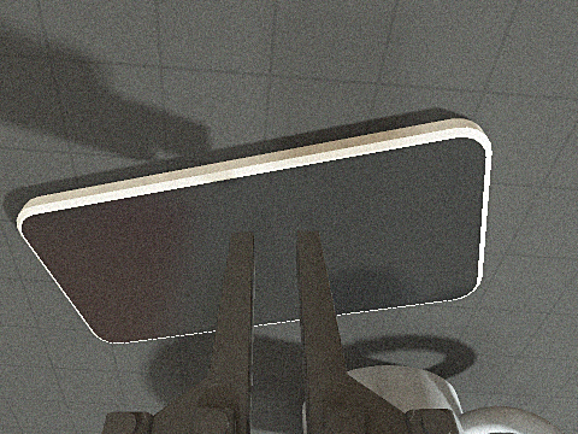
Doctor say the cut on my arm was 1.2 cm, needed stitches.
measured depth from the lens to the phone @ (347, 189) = 14 cm
